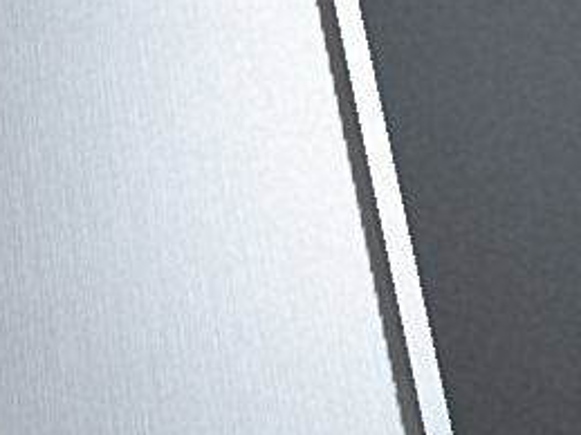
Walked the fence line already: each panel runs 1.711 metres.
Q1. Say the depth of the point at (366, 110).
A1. Measured from the camera, the point at (366, 110) is 0.515 metres away.

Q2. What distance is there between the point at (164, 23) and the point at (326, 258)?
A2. Measured in 3D, the distance from the point at (164, 23) to the point at (326, 258) is 0.089 metres.

